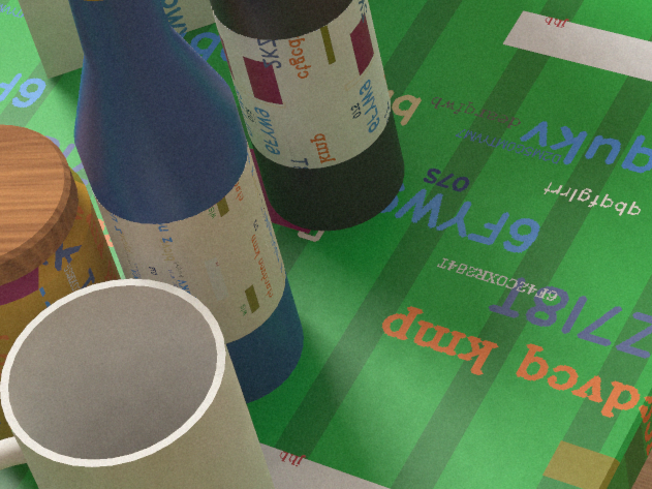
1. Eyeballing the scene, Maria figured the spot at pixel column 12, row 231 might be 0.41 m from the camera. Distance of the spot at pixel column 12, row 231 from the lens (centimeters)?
86.4 centimetres
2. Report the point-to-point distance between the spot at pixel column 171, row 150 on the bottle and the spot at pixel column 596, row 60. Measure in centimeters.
26.3 centimetres
